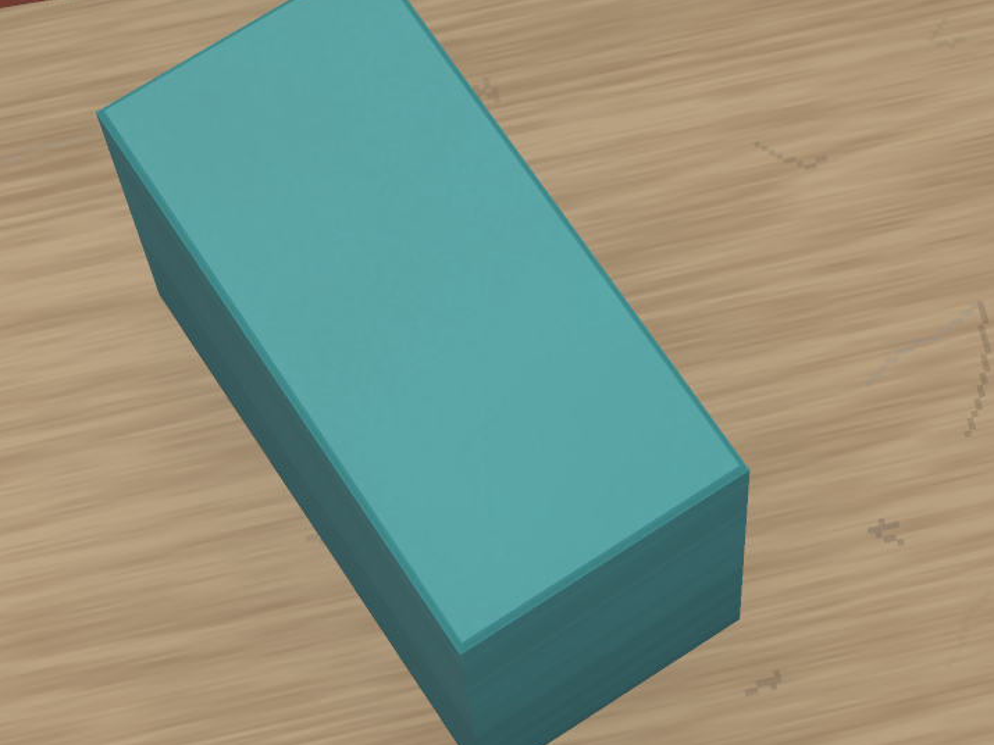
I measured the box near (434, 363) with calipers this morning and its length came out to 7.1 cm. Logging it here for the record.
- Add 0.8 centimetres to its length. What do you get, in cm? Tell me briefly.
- That comes to 7.9 centimetres.
